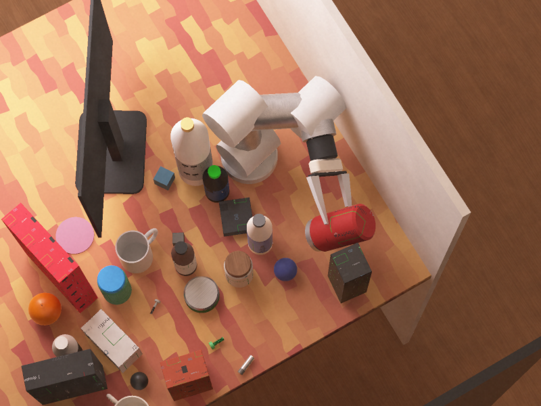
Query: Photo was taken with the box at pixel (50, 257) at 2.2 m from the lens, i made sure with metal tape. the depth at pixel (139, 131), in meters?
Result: about 2.52 m
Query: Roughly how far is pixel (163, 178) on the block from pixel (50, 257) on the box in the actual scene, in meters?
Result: about 0.35 m
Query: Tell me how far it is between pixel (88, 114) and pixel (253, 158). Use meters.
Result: about 0.36 m
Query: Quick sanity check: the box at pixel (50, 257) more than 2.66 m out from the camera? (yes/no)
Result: no
